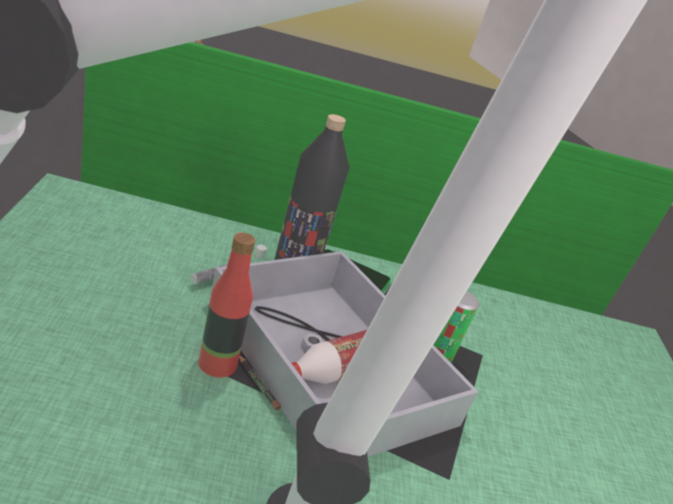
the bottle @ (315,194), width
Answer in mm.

85

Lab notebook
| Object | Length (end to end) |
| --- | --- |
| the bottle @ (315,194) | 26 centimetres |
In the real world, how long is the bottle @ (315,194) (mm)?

260

